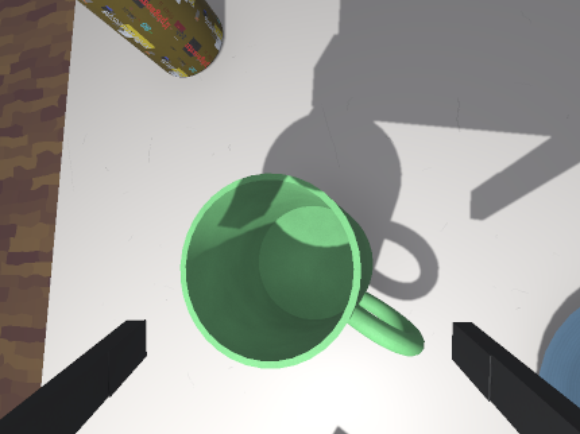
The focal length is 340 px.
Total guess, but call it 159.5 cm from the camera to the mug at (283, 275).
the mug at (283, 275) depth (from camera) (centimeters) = 24.7
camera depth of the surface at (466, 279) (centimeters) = 21.7
